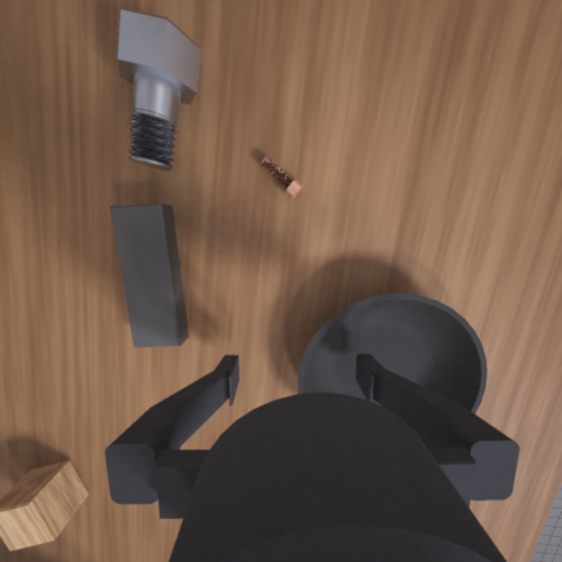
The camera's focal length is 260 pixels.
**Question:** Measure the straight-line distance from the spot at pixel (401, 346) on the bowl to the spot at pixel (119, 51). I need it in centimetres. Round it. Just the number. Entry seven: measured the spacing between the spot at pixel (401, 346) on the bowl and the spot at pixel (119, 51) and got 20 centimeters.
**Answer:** 20

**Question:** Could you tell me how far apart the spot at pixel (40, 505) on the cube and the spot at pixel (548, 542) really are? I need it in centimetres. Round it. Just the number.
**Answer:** 162

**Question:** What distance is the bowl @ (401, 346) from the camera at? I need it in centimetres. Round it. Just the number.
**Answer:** 16

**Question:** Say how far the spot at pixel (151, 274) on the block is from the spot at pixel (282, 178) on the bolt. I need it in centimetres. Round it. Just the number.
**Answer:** 9

